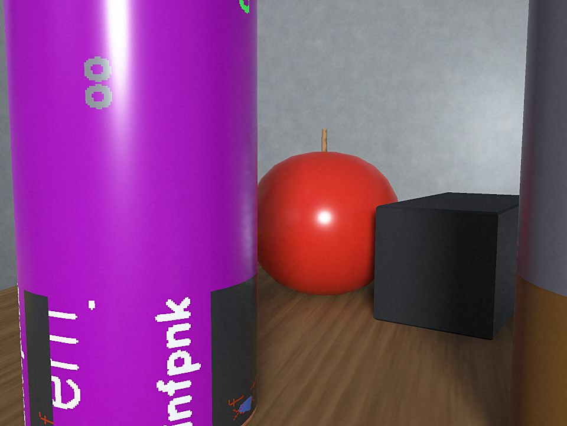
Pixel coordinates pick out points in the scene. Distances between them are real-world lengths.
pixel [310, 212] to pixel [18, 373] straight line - 4.6 inches
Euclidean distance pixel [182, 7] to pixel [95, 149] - 1.2 inches
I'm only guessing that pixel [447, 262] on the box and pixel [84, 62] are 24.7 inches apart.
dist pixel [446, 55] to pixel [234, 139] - 118.9 inches
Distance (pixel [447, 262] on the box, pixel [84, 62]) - 5.6 inches
